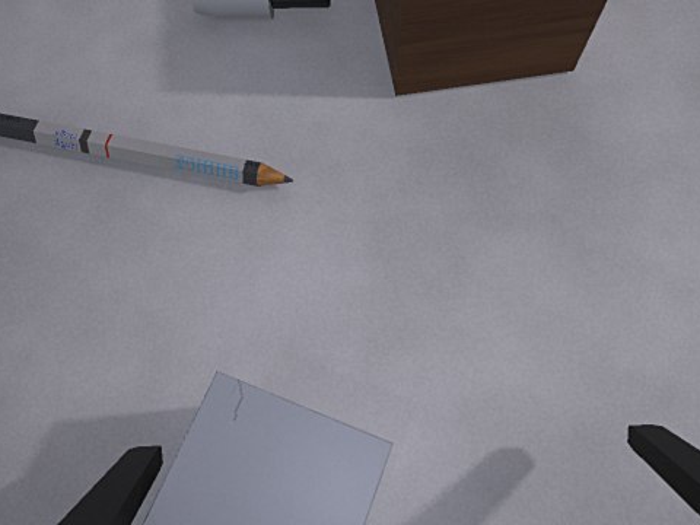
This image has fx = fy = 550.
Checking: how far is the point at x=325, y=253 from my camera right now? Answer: 14.1 cm.
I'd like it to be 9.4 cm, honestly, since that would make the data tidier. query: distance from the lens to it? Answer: 14.1 cm.
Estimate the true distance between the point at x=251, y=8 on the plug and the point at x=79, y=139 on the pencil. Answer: 6.3 cm.
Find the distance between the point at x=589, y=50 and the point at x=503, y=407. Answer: 10.8 cm.
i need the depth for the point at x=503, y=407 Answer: 12.4 cm.
